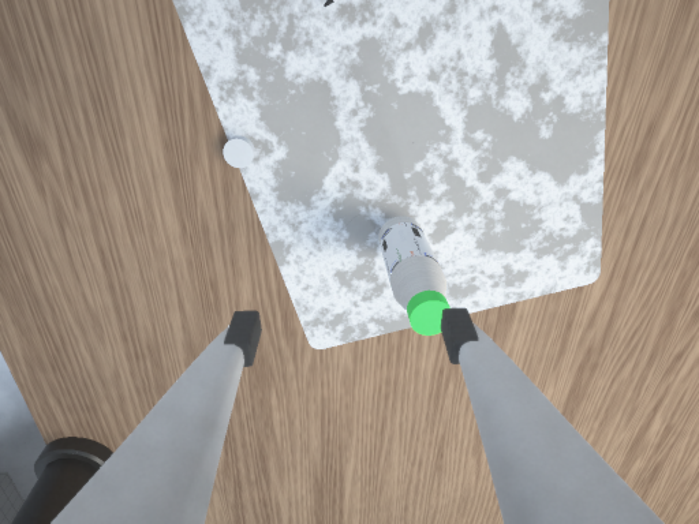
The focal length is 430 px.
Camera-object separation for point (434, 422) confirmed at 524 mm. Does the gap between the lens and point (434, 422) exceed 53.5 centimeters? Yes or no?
No
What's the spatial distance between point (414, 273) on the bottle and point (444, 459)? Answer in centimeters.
36.1 centimeters
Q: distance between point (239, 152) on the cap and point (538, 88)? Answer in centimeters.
24.2 centimeters
